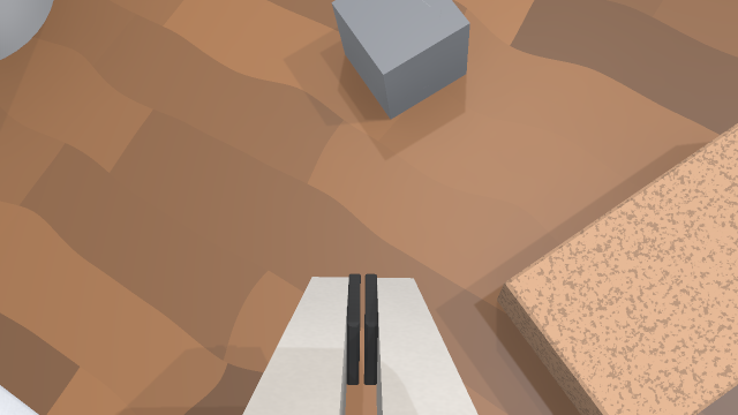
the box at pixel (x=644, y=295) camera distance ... 14 centimeters
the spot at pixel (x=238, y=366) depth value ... 17 centimeters
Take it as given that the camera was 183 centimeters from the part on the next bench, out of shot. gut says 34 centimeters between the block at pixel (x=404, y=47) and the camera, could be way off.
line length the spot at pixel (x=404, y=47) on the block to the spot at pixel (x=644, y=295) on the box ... 8 centimeters
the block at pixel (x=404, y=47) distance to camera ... 17 centimeters
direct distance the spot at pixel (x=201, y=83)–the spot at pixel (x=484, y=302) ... 10 centimeters
